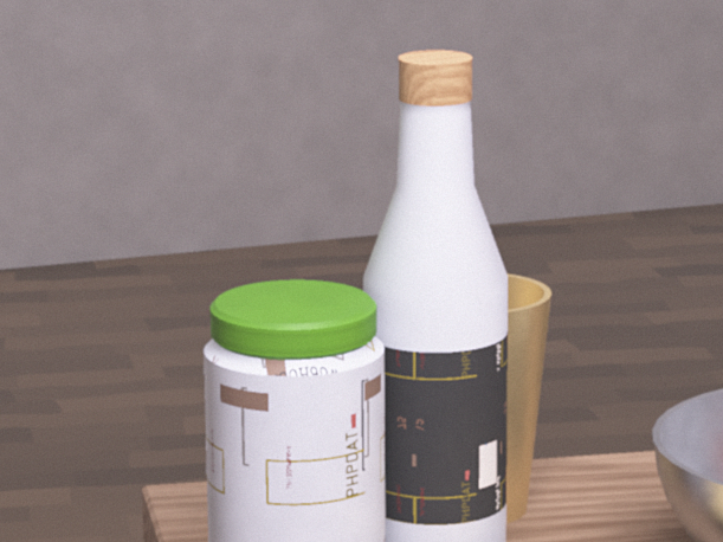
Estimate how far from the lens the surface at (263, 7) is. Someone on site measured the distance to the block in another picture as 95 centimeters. 426.1 centimeters
